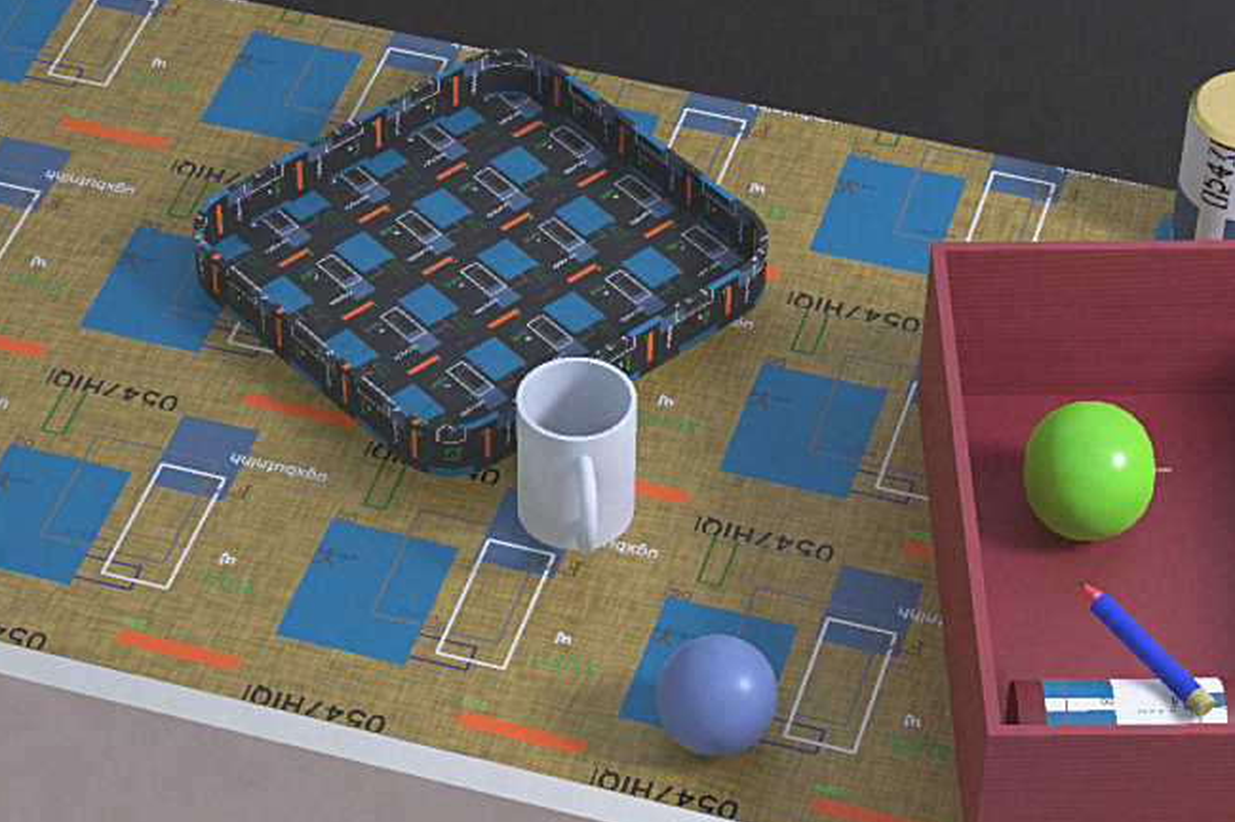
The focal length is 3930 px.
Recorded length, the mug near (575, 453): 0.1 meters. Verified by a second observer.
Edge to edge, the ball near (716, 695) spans 0.06 meters.
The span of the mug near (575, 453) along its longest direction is 0.1 meters.
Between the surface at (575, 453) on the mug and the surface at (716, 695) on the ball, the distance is 0.17 meters.
